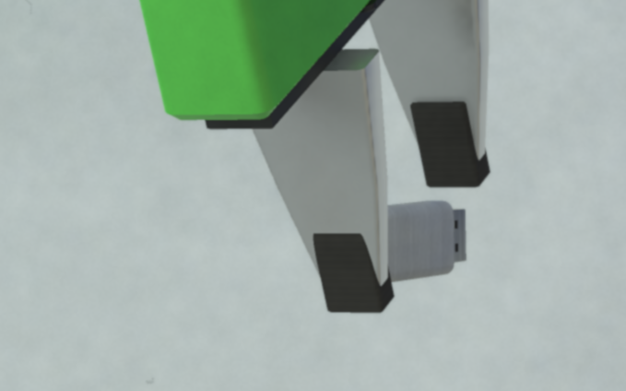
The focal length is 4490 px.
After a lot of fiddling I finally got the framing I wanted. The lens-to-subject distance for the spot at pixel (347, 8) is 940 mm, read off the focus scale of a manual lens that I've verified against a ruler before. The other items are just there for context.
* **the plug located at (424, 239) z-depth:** 996 mm
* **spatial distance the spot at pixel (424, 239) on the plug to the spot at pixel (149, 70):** 328 mm
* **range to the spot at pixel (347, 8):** 940 mm
